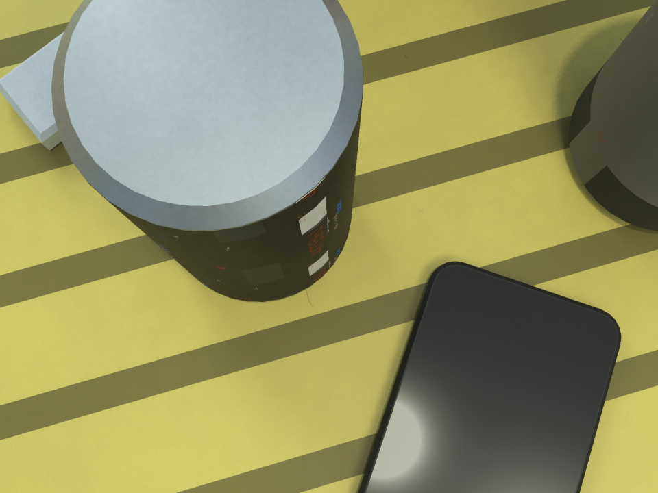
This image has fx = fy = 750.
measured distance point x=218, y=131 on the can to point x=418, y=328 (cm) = 12.9
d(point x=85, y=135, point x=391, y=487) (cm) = 15.6
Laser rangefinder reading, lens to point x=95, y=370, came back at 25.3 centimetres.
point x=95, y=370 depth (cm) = 25.3
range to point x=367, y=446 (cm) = 24.7
